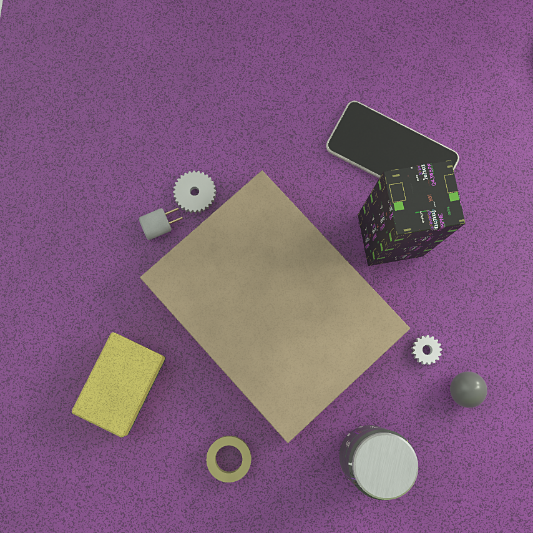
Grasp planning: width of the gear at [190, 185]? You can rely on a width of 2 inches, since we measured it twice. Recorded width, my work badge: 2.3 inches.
Edge to edge, the gear at [190, 185] spans 2 inches.

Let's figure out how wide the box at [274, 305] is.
The width of the box at [274, 305] is 10 inches.

